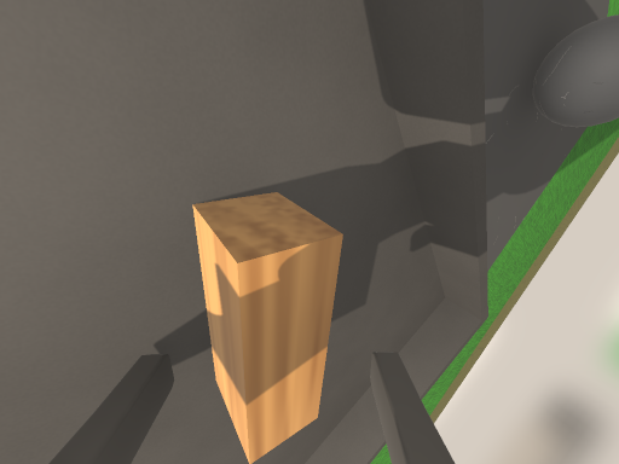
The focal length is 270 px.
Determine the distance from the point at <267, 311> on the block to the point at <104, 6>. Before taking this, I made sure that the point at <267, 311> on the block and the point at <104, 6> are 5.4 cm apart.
5.4 cm
